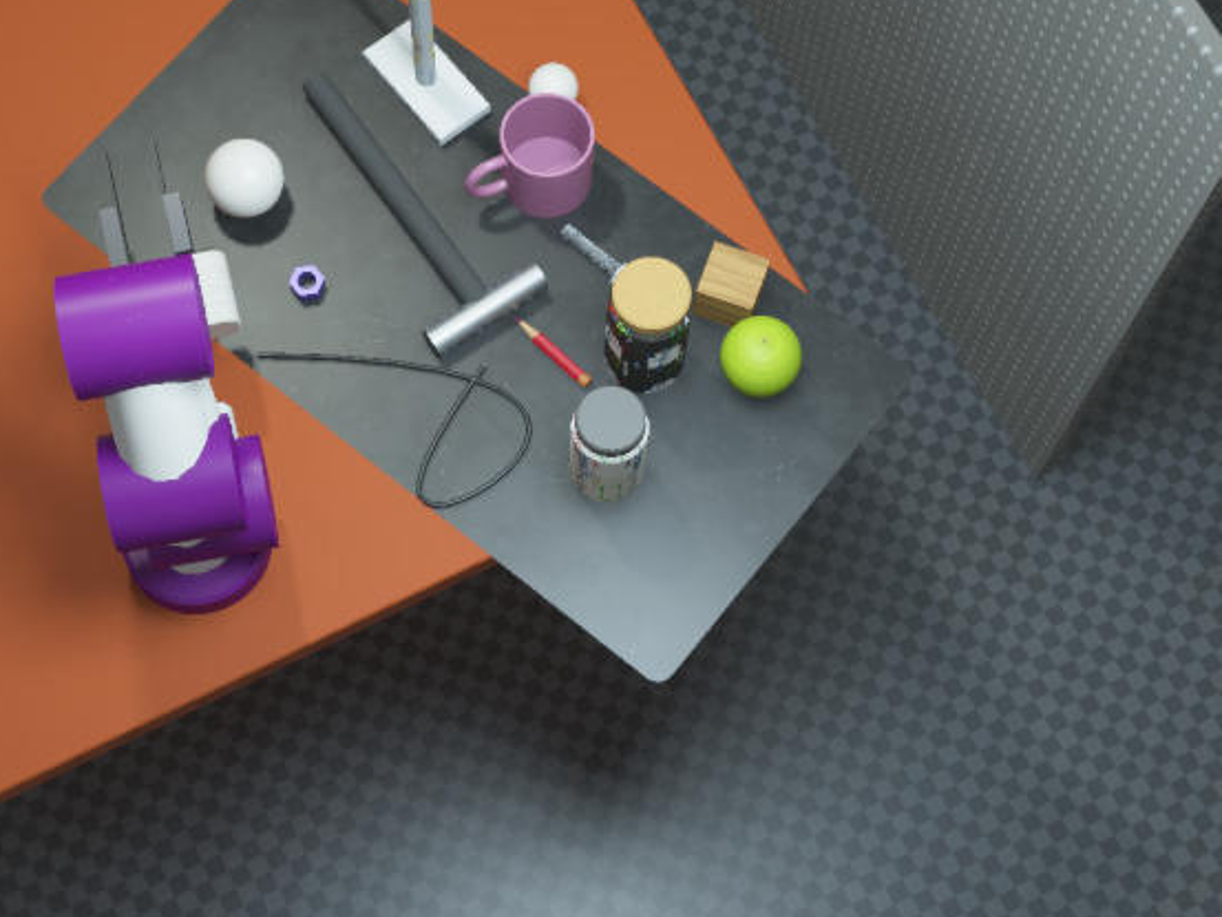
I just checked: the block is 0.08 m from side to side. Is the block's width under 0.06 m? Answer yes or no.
No.
